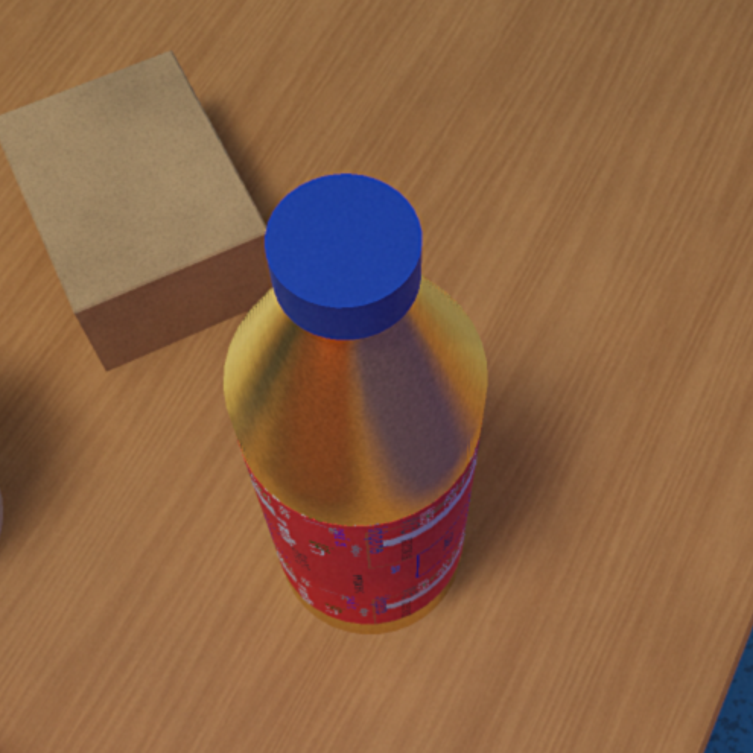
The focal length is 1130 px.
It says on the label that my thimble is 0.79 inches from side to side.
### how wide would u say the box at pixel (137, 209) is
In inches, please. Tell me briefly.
2.8 inches

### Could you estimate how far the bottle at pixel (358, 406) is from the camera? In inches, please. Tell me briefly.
9.4 inches.

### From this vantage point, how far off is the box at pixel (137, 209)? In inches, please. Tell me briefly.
15.6 inches from the camera.

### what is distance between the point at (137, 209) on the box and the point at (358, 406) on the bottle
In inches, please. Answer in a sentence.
That's roughly 7.5 inches.

